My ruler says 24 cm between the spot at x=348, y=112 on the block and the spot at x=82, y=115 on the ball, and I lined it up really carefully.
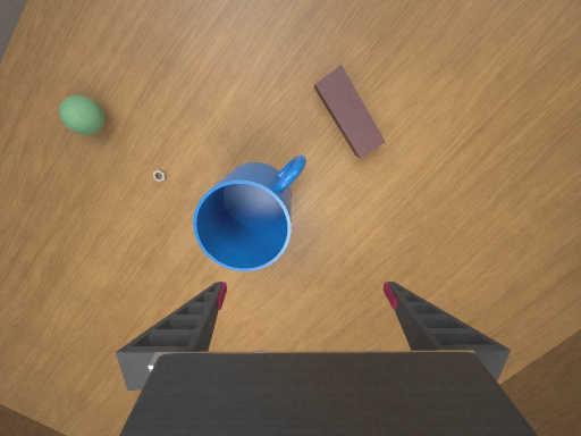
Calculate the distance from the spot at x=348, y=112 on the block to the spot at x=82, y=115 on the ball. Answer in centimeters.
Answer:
24 cm
